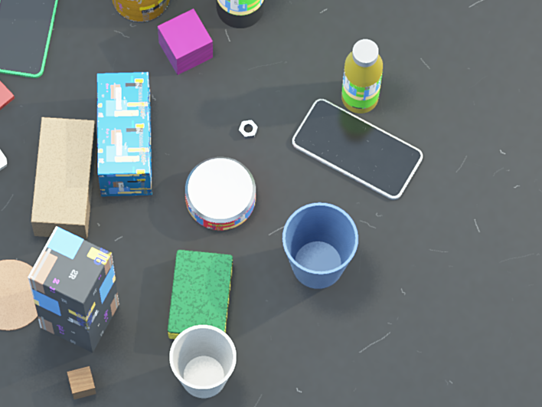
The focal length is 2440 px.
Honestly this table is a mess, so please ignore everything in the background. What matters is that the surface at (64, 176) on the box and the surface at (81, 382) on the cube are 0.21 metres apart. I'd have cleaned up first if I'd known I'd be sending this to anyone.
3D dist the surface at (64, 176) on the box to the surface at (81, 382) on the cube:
0.21 metres
